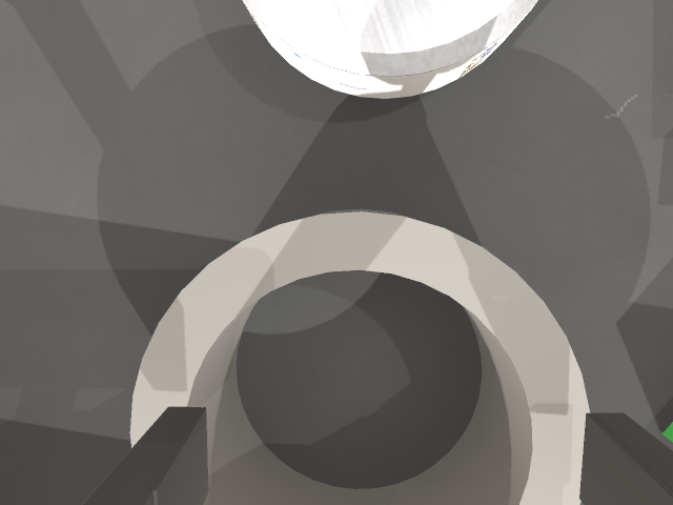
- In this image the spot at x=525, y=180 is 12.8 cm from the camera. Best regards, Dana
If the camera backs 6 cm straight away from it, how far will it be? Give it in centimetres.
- 18.8 cm
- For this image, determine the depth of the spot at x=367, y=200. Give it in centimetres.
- 13 cm
